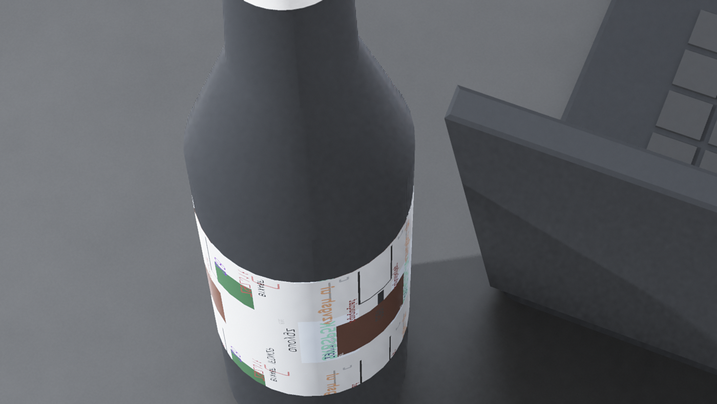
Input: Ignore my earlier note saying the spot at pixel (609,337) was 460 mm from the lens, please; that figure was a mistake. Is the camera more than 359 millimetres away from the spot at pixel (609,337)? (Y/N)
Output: Y
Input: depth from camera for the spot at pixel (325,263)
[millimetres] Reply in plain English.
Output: That's 421 millimetres.
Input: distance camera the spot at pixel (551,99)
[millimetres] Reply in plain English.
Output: 594 millimetres or so.
